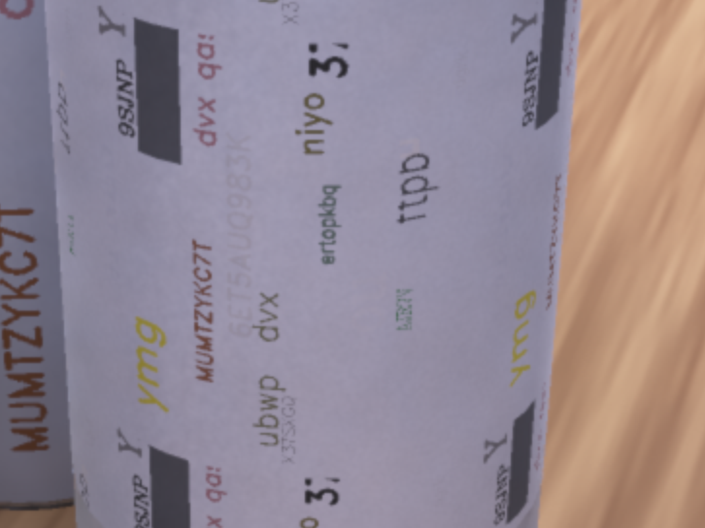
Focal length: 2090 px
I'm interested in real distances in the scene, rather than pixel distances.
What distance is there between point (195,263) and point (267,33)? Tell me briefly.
The straight-line distance between point (195,263) and point (267,33) is 0.04 m.
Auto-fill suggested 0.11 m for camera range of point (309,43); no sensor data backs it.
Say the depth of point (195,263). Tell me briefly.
The camera sees point (195,263) at a depth of 0.28 m.
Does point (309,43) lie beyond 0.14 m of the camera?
yes
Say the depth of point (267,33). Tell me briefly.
The distance from the camera to point (267,33) is 0.26 m.
